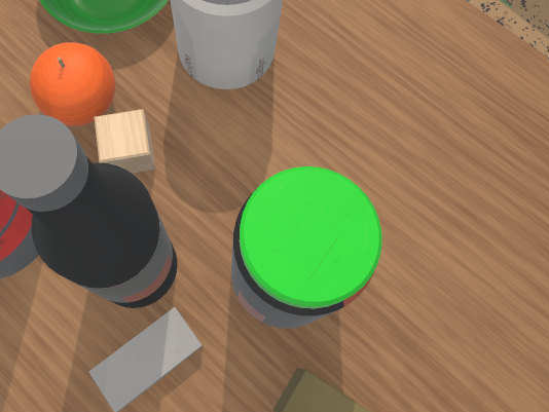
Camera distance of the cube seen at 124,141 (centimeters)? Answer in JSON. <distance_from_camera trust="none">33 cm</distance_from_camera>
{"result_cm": 39.3}

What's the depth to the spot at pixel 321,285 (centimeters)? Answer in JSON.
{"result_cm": 27.6}

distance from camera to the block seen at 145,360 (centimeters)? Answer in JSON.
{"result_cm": 37.5}

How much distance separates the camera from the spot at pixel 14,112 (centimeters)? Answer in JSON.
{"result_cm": 42.9}

